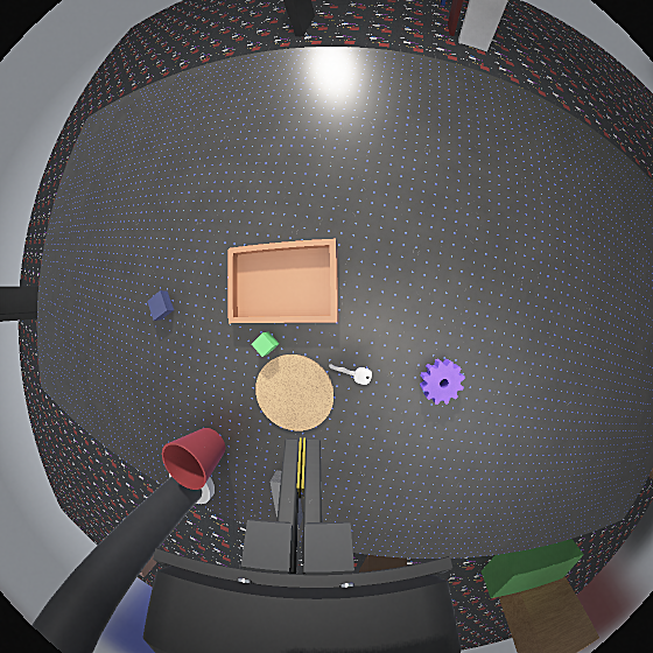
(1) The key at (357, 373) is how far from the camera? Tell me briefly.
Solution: 31.1 centimetres, roughly.
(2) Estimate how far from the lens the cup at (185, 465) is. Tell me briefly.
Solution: Around 31.1 centimetres.
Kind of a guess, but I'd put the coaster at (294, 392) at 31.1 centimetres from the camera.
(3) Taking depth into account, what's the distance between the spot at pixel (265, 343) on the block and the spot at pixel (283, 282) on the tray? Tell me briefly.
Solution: ~7.7 centimetres
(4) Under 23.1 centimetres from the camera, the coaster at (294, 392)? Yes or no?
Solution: No
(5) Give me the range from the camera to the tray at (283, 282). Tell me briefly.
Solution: 31.6 centimetres from the camera.
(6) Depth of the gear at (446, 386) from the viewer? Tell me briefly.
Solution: Approximately 28.4 centimetres.
